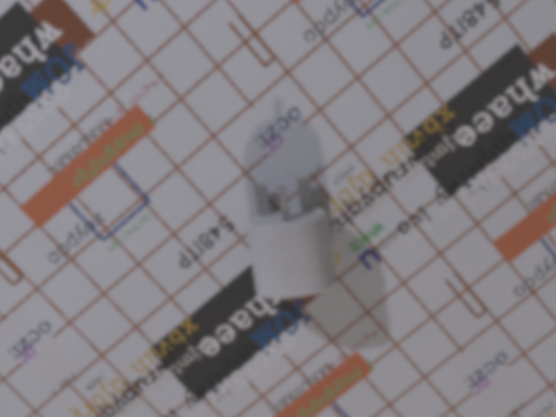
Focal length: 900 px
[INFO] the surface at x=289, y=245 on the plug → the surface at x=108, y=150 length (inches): 4.1
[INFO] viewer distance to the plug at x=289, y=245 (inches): 17.1
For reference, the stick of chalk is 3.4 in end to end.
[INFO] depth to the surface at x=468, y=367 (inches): 19
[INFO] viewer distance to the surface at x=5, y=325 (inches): 18.8
